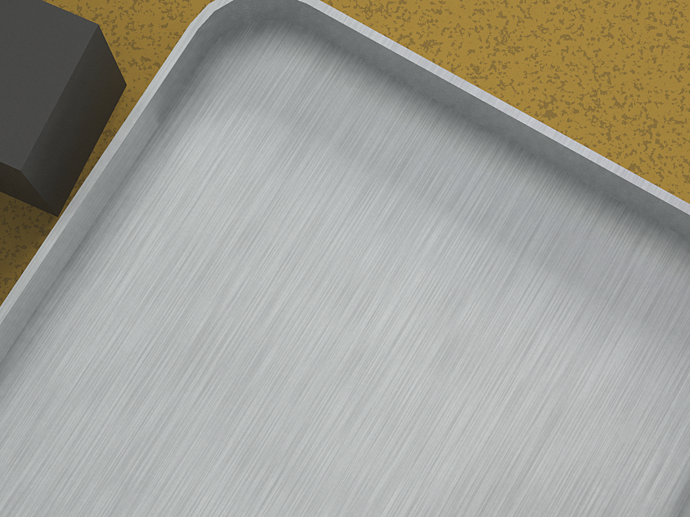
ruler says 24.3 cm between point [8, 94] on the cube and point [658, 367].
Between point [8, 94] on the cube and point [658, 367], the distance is 24.3 cm.
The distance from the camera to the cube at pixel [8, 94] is 46.4 cm.
